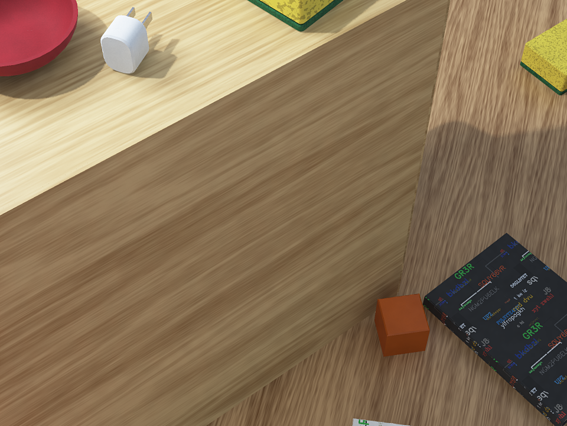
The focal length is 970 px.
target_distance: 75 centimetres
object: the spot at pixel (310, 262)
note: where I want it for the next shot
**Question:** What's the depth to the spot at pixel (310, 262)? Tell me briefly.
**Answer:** Relative to the camera, the spot at pixel (310, 262) sits at a depth of 87.4 centimetres.

